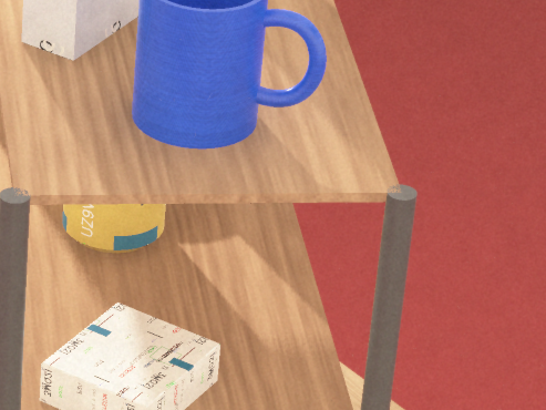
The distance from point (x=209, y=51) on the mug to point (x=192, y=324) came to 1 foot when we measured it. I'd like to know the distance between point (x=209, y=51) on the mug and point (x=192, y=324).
1 foot
